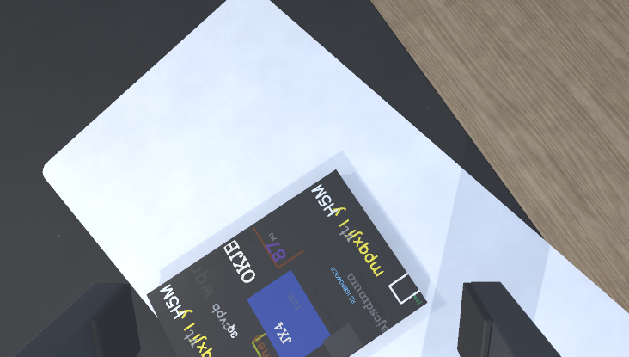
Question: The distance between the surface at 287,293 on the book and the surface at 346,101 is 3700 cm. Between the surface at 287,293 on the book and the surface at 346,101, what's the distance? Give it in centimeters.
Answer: About 19.7 cm, going by the photo. Is 3700 cm a typo?

